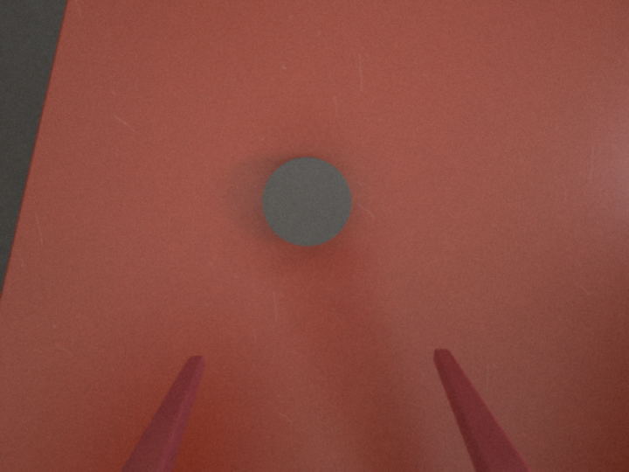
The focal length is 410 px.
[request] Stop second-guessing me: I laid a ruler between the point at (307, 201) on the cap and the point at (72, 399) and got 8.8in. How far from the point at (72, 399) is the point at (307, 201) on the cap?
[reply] 8.8in
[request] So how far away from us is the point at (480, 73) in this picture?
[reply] ~10.2in
